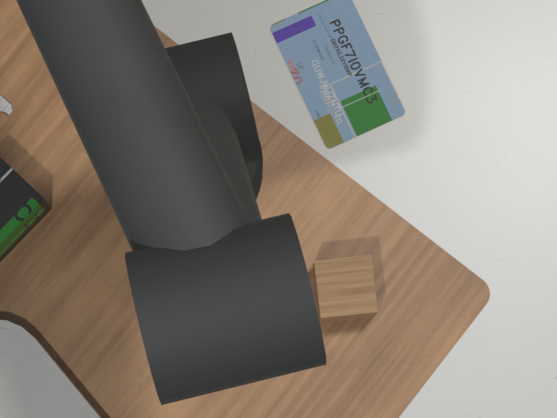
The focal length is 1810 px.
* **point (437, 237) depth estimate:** 43.6 inches
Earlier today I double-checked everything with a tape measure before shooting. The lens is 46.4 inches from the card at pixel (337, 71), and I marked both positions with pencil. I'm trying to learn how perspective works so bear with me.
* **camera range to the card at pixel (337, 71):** 46.4 inches
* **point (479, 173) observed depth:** 46.1 inches
